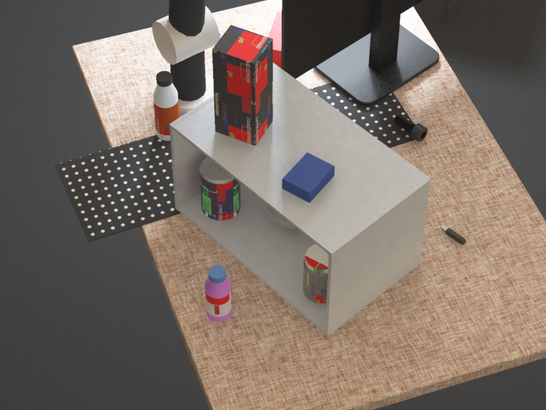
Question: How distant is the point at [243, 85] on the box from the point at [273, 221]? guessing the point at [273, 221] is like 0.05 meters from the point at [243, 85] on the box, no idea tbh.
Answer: Roughly 0.36 meters

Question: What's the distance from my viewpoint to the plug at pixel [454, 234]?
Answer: Roughly 2.78 meters

